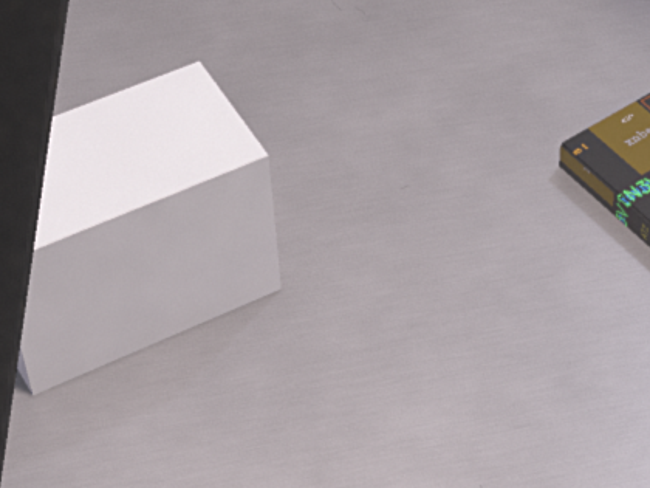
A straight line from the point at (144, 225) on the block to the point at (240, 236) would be 3.9 cm long.
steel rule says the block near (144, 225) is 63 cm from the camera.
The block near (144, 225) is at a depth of 63 cm.
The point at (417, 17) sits 76.9 cm from the camera.
